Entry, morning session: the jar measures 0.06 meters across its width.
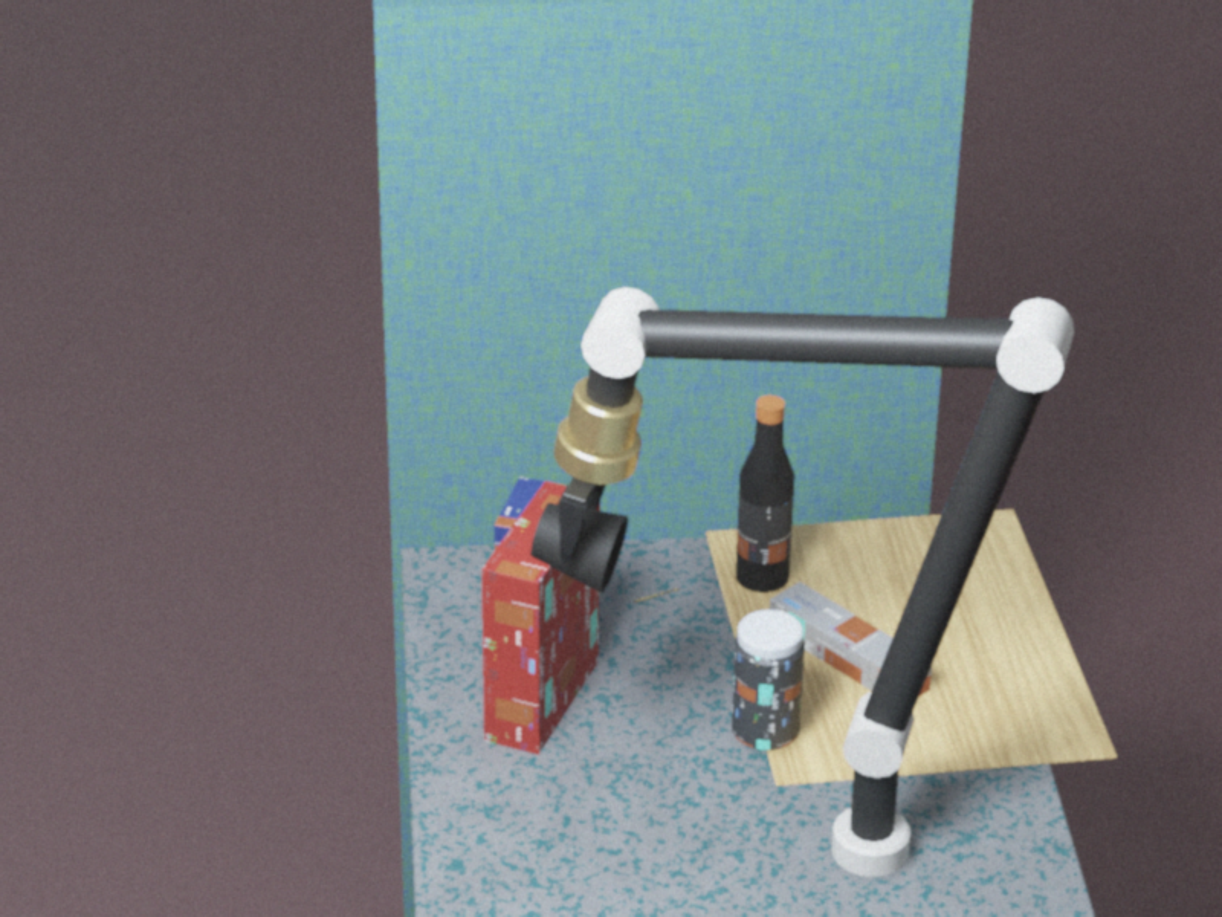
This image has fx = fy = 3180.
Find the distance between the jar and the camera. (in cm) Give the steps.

Real size ≈ 6.0 cm (as stated)
Opposite edges: (733, 678), (801, 682)
Apparent size = √((801 − 733)² + (682 − 678)²) = 68 px
Distance from the camera = focal length × real size / apparent size = 3180 × 6.0 / 68 = 280.6 cm
